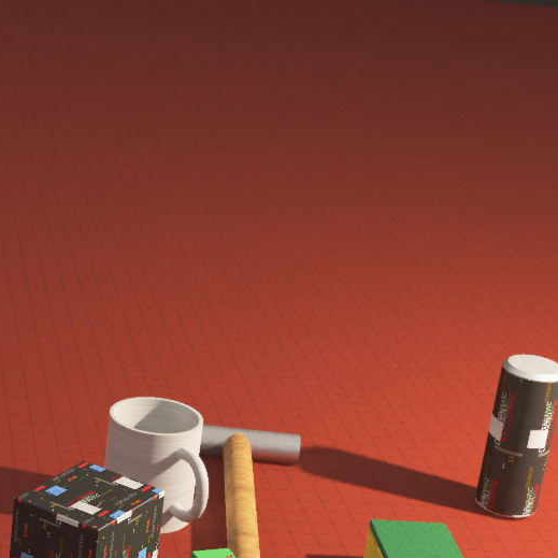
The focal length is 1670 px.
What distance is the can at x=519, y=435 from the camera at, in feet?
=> Approximately 4.6 feet
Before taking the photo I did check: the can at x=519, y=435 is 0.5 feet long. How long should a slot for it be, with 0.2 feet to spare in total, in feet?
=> 0.7 feet
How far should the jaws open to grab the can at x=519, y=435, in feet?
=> Approximately 0.2 feet
